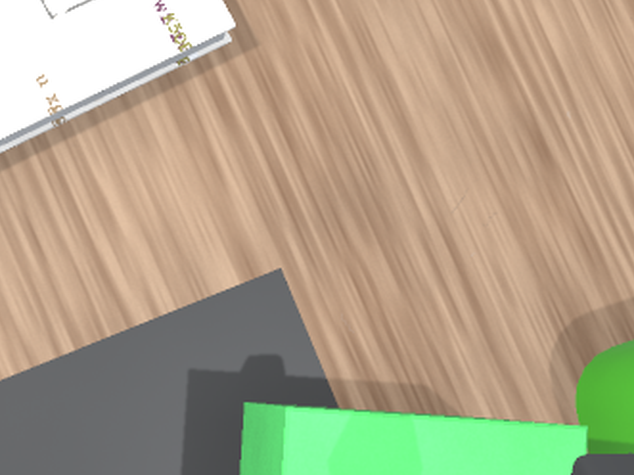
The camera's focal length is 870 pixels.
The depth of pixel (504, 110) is 0.28 m.
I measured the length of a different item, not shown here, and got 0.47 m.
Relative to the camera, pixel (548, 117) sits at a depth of 0.28 m.
